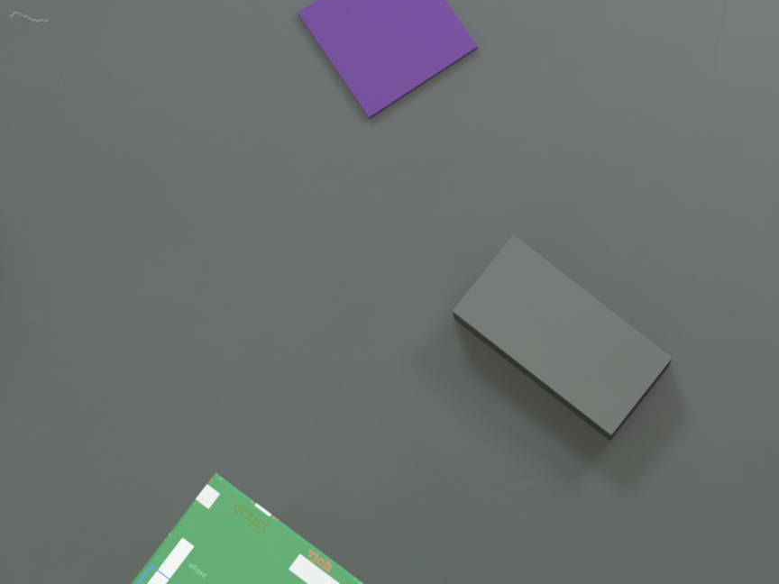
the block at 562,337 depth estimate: 0.97 metres
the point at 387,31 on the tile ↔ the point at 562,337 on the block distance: 0.135 metres
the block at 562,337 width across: 0.037 metres
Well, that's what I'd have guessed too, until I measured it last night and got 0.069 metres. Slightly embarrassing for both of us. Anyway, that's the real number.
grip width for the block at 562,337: 0.069 metres
